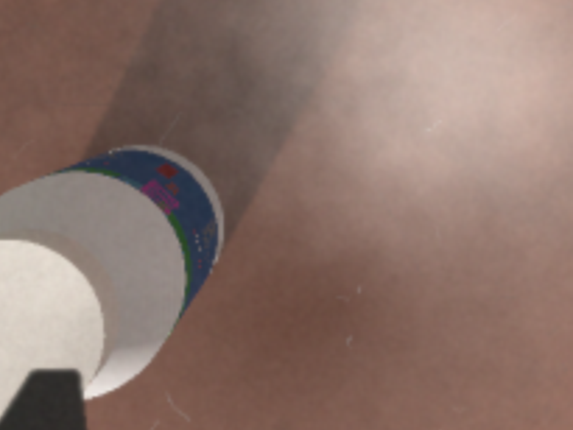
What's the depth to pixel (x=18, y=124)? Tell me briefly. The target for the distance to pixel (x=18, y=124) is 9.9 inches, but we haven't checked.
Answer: I'd estimate 12.9 inches.
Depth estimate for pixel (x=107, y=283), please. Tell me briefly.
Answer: Approximately 8.5 inches.
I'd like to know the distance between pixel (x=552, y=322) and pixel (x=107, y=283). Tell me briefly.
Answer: I get 5.9 inches.
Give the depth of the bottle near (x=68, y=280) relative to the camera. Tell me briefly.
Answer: It's roughly 8.1 inches from the lens.
